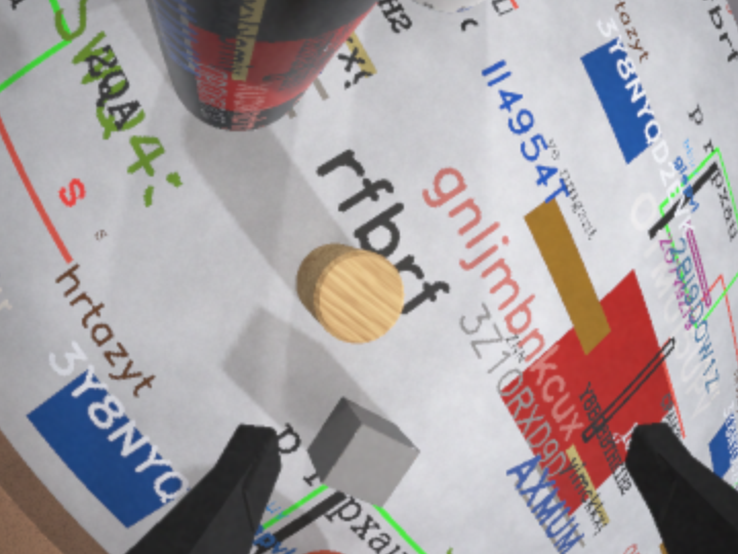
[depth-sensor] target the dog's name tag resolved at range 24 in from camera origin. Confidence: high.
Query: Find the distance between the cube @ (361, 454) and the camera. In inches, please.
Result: 6.6 in or so.
